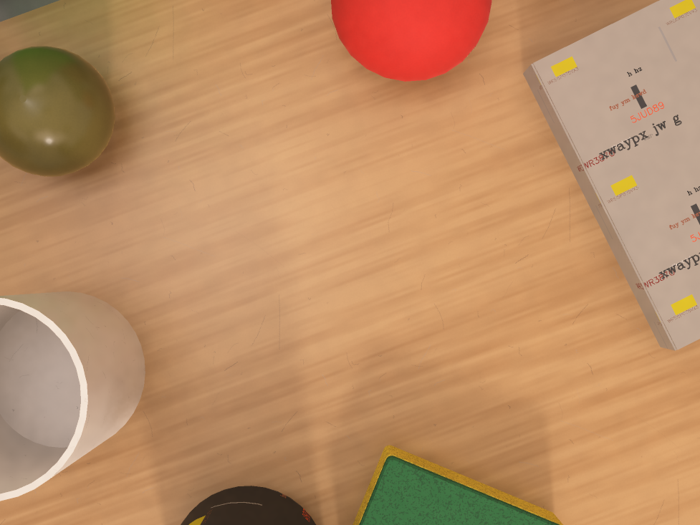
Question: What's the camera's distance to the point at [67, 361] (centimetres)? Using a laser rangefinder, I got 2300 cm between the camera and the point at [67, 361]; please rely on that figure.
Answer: 2300 cm can't be right. It looks like about 45.8 cm.

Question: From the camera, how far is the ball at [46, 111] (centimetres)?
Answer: Approx. 39.9 cm.

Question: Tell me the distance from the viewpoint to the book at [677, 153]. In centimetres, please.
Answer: Approx. 44.2 cm.

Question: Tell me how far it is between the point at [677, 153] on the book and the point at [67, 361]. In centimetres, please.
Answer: Approx. 35 cm.

